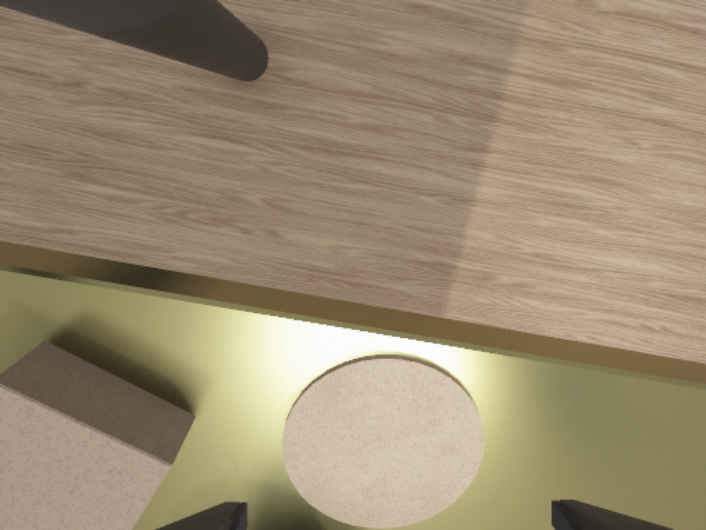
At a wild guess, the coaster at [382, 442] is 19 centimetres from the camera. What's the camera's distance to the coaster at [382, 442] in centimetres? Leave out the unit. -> 22.7
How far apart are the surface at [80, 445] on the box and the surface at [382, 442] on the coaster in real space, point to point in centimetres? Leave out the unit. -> 12.8
